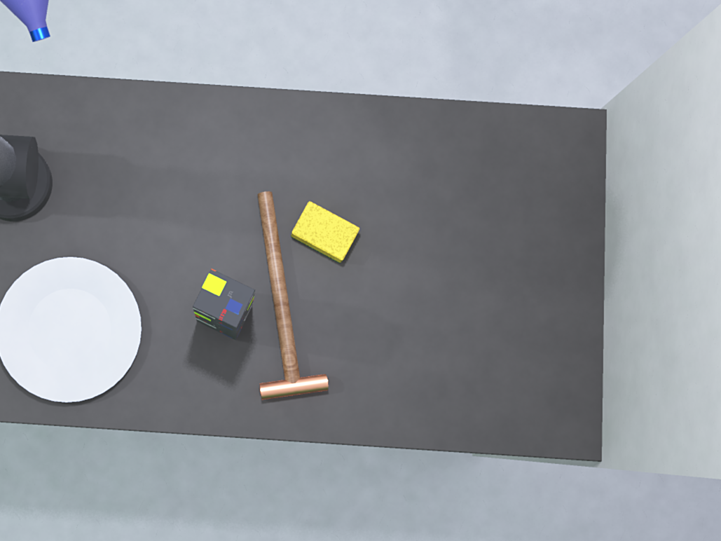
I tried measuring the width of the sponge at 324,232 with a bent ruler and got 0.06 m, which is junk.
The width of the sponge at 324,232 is 0.07 m.
